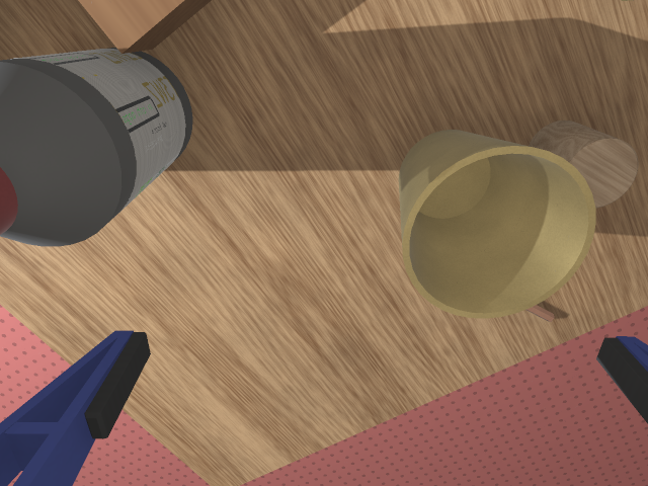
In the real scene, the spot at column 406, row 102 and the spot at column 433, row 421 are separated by 1235 millimeters, point to point.
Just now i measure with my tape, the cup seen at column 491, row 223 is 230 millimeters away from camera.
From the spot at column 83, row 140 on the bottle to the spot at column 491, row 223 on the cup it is 189 millimeters.
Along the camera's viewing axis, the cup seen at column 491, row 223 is 230 millimeters out.
